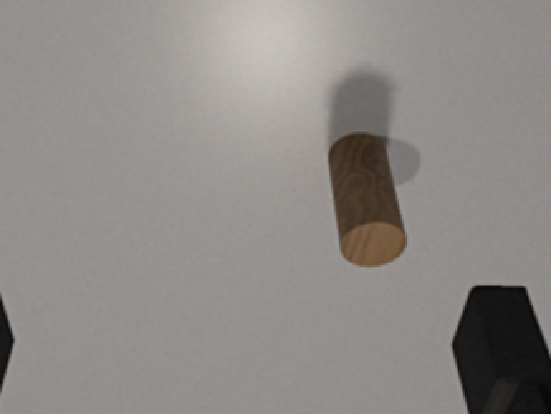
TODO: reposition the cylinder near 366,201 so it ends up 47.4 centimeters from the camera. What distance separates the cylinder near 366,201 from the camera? Around 34.9 centimeters.
